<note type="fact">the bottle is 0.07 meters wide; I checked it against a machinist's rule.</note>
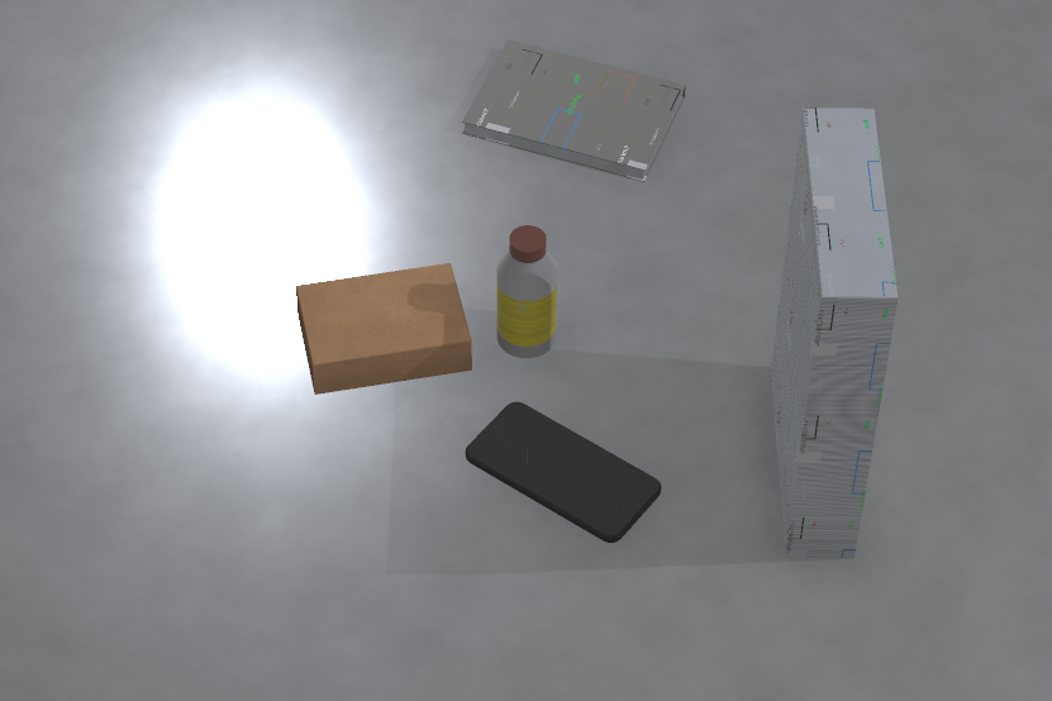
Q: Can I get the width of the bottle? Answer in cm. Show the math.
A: True span ≈ 7.0 cm (from the question)
So the width is 7.0 cm.
